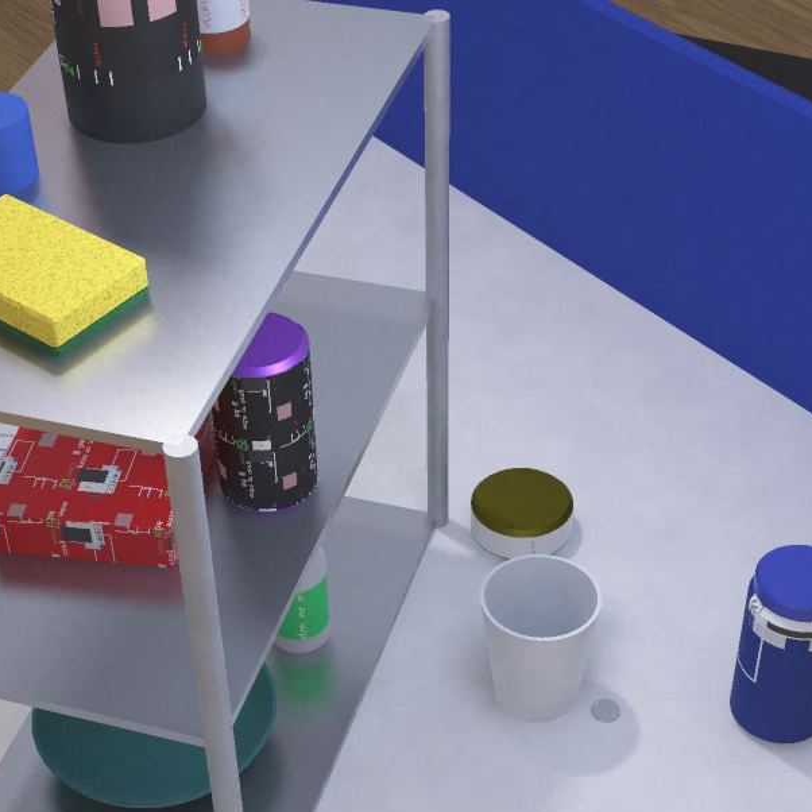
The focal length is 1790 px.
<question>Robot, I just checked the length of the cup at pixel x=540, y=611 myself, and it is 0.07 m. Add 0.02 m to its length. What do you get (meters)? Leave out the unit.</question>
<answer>0.09</answer>
